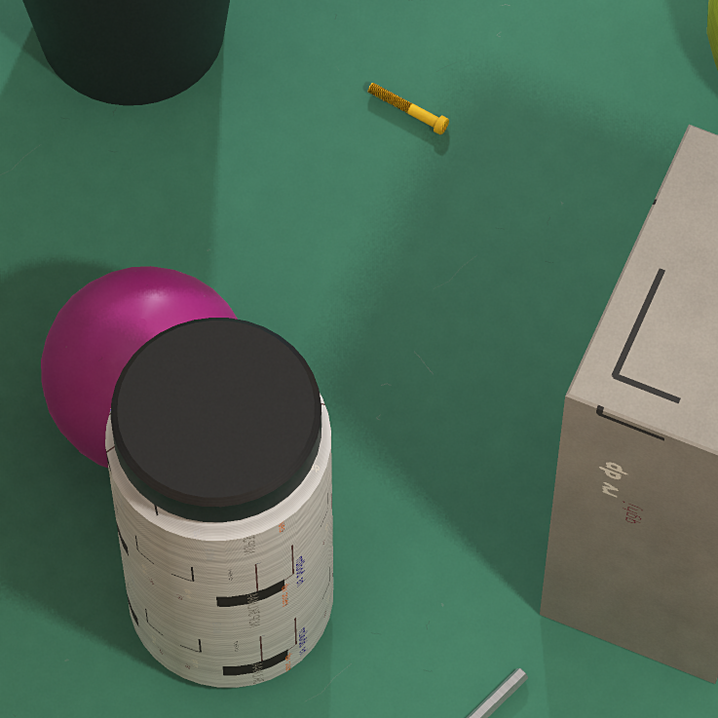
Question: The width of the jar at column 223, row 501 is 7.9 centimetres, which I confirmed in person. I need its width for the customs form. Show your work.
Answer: True size ≈ 7.9 cm (given)
No estimate is needed, so the answer is 7.9 cm.
